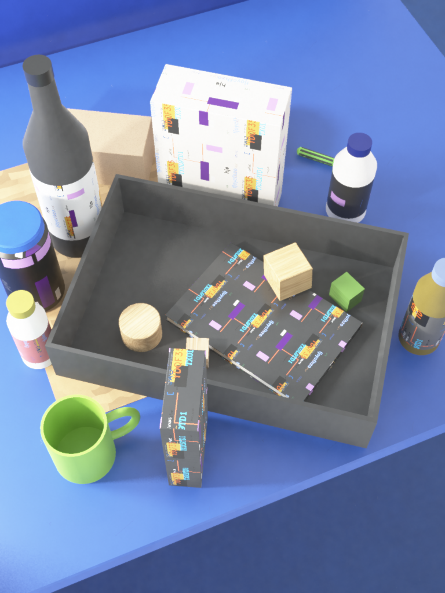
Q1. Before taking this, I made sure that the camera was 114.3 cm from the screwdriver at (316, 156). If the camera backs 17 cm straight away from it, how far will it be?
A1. 131.3 cm

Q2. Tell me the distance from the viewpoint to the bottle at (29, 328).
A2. roughly 90.8 cm

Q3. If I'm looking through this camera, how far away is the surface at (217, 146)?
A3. roughly 97.7 cm

